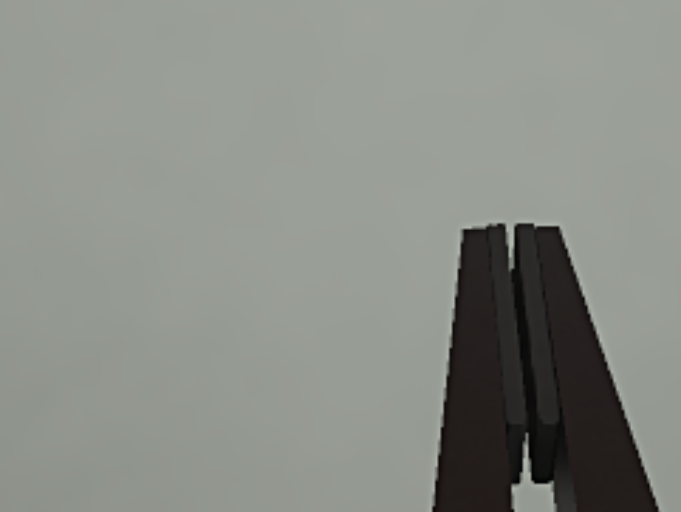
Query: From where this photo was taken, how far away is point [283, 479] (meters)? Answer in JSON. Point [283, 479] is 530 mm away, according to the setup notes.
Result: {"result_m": 0.53}
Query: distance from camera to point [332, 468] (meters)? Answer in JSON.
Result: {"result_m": 0.522}
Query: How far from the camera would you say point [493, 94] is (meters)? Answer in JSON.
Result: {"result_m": 0.345}
